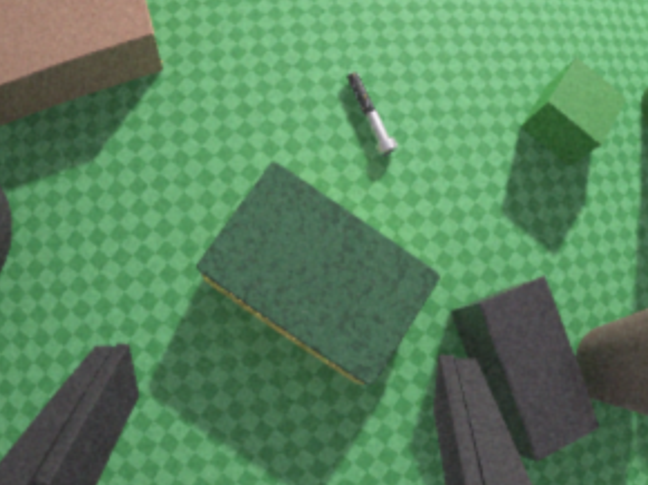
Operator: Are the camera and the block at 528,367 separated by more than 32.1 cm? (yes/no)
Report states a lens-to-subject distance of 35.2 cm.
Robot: yes
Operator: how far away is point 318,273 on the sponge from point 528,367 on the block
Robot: 14.2 cm
